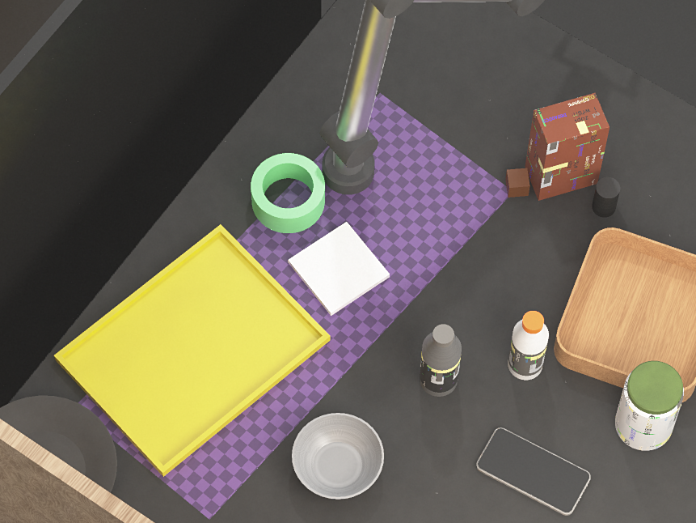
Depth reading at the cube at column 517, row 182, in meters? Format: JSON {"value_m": 3.74}
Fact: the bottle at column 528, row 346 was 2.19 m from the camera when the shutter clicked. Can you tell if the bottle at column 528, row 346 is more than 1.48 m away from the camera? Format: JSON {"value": true}
